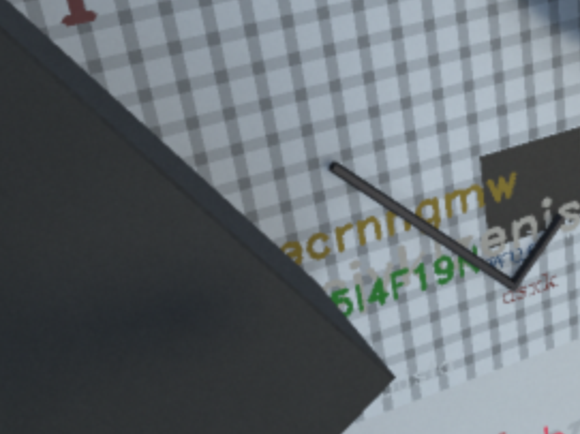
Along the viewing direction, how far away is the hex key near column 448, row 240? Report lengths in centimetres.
About 23.2 centimeters from the camera.
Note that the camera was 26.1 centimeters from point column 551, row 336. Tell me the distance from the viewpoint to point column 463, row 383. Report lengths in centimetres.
The camera is 25.6 centimeters from point column 463, row 383.
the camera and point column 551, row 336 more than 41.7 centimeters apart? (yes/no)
no
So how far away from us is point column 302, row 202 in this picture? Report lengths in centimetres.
21.7 centimeters.
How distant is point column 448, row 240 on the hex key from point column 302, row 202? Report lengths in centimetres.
I get 4.6 centimeters.
